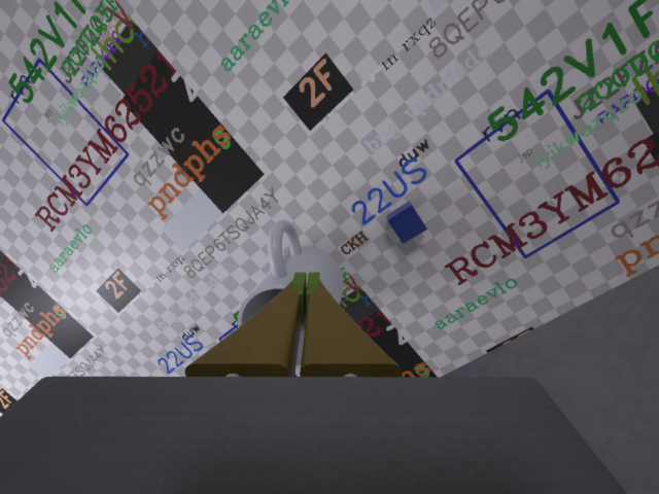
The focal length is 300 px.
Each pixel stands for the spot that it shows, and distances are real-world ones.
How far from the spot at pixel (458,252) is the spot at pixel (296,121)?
181 millimetres

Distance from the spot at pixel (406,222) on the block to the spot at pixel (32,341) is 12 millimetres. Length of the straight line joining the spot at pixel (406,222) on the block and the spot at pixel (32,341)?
That 12 millimetres doesn't fit this picture. I'd estimate 478 millimetres.

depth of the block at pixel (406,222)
241 millimetres

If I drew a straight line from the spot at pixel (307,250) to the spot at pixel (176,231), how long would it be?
137 millimetres

